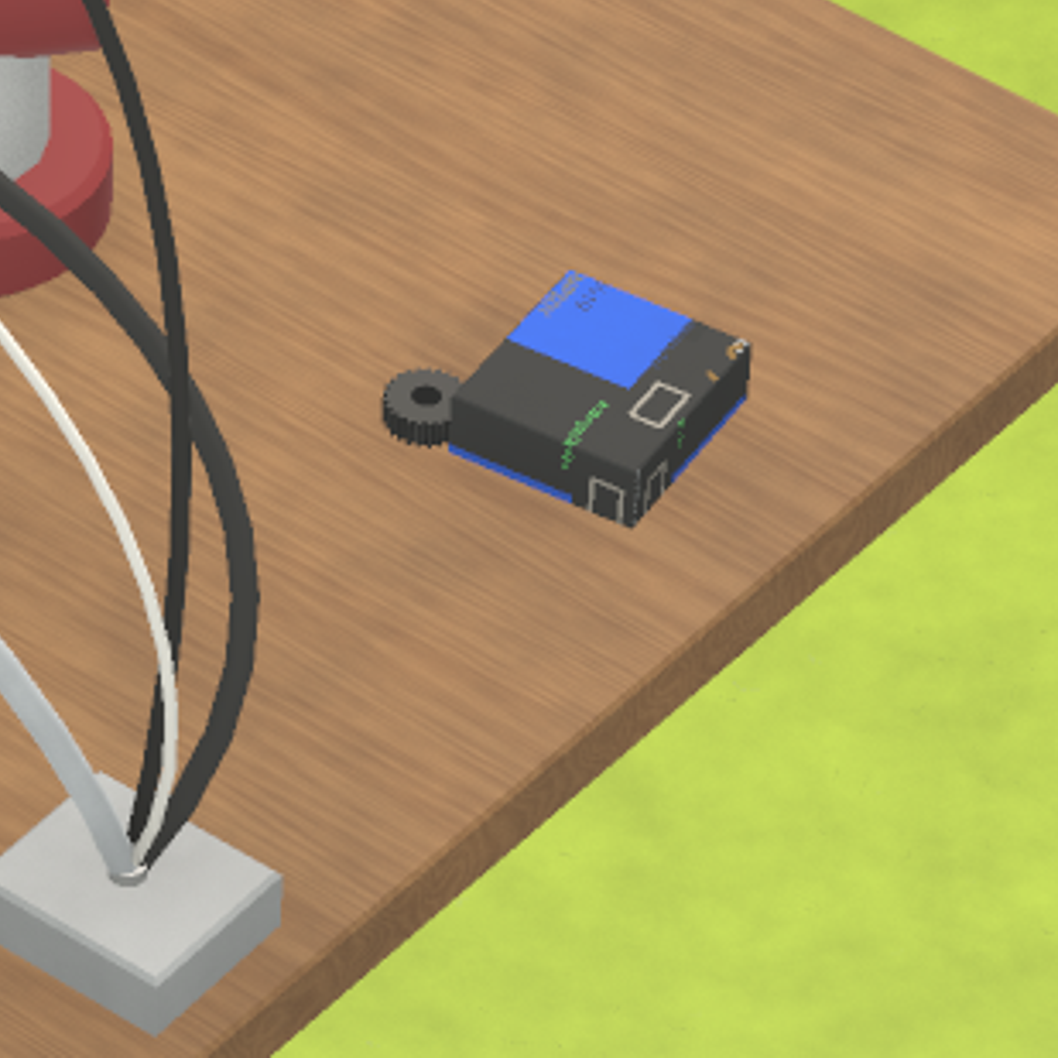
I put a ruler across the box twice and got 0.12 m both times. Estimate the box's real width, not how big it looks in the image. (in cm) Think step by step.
Real span = 12.0 cm (as stated)
So the width is 12.0 cm.
